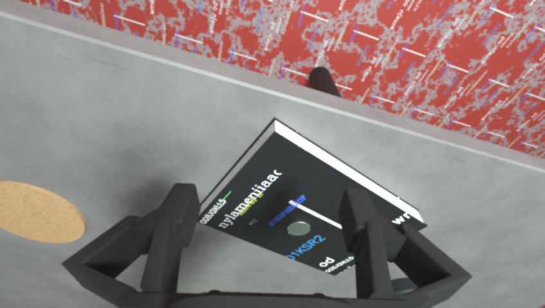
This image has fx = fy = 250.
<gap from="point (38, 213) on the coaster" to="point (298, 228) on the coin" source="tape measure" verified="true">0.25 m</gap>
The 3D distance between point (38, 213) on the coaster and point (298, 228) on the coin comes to 0.25 m.
